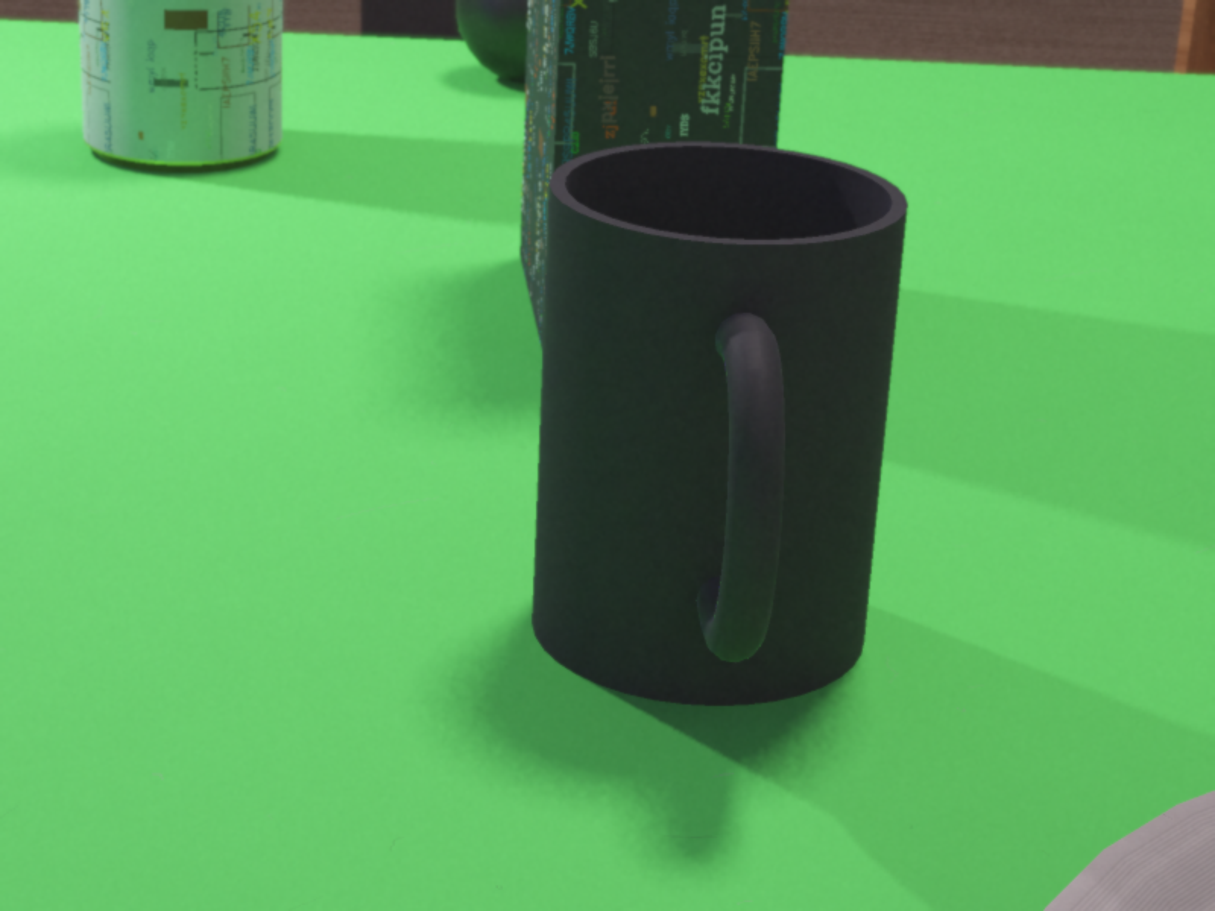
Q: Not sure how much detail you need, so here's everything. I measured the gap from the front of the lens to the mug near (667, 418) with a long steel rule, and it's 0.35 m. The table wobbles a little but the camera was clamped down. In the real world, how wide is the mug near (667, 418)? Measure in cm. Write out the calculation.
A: Depth = 35.0 cm, as given
Opposite edges: (541, 407), (883, 440)
Apparent span = sqrt((883 - 541)^2 + (440 - 407)^2) = 344 px
Focal length ≈ 2420 px
True span = depth * apparent span / focal length = 35.0 * 344 / 2420 = 5.0 cm
